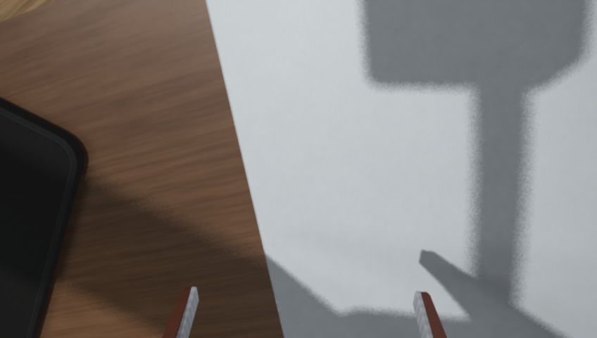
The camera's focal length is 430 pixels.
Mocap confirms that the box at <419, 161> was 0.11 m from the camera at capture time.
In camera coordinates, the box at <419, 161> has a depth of 0.11 m.
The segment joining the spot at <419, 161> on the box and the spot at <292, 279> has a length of 0.052 m.
